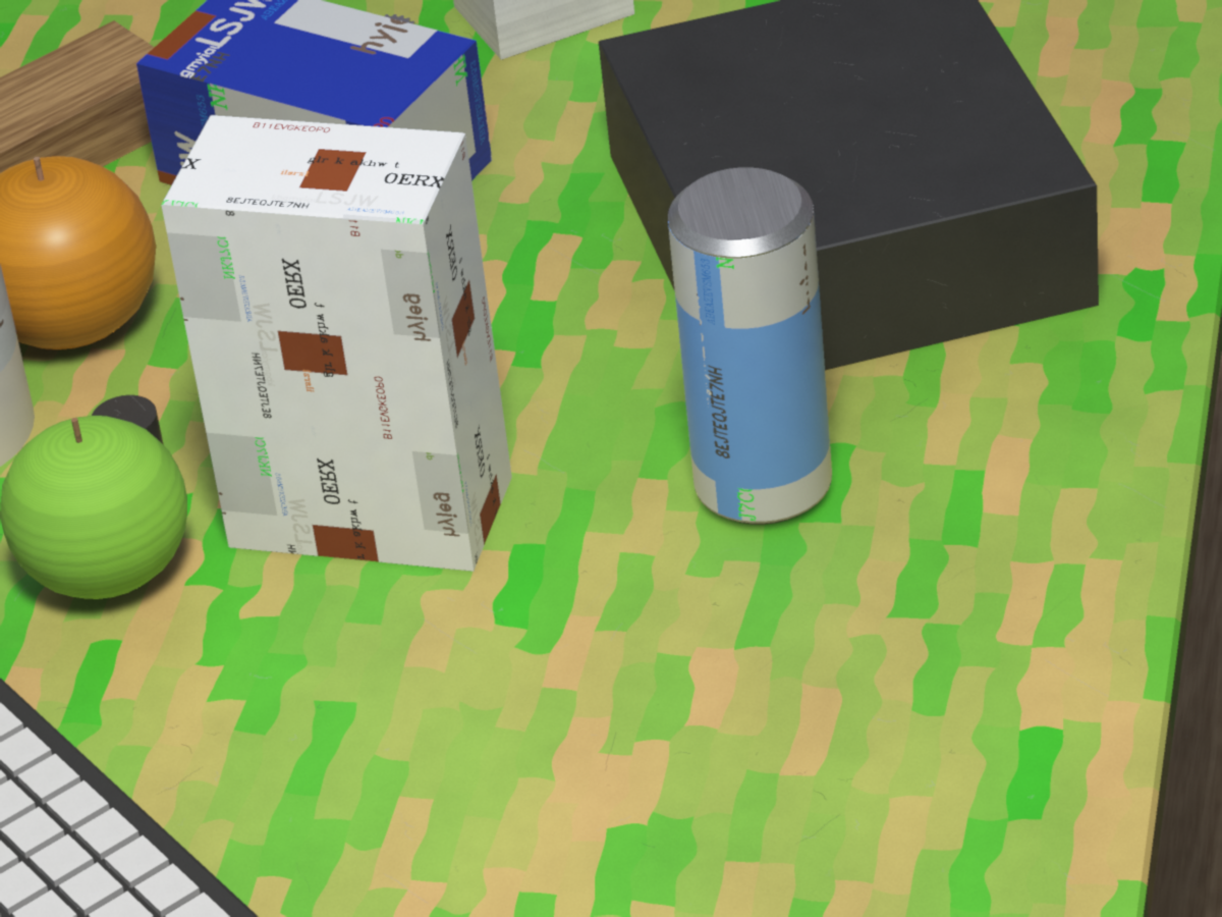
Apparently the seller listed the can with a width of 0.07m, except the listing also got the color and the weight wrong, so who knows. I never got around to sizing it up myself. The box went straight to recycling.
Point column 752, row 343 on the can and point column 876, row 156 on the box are 0.16m apart.
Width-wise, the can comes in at 0.05m.
